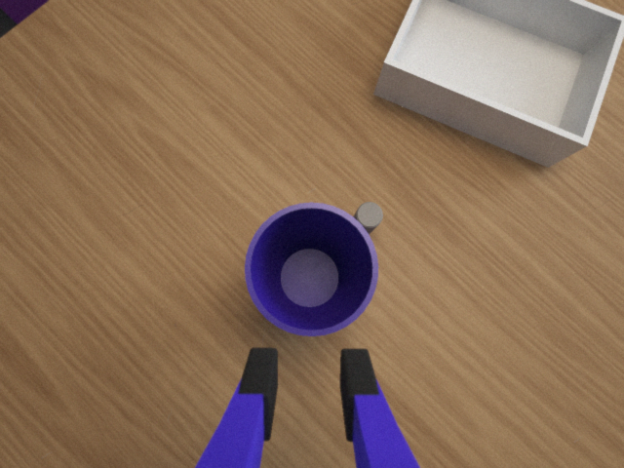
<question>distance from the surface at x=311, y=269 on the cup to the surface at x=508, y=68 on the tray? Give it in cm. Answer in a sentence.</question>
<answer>I'd say 23.1 centimetres.</answer>
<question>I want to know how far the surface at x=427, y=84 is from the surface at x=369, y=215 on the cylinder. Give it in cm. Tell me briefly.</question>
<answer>Just about 10.5 centimetres.</answer>
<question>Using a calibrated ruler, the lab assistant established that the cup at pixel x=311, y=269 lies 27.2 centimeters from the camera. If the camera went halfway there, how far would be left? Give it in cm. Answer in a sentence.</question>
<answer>It works out to 13.6 centimetres.</answer>
